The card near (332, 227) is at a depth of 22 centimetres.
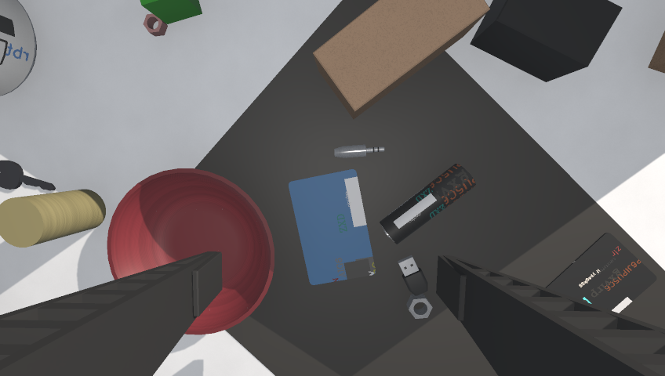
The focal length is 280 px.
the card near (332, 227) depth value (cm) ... 22
